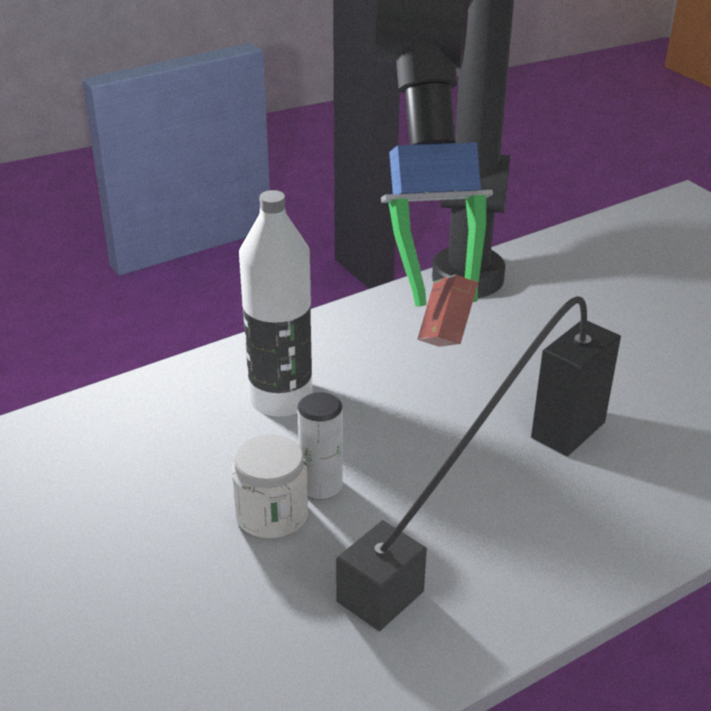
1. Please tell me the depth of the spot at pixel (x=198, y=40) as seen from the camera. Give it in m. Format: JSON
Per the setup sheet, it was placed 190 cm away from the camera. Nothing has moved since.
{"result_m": 1.9}
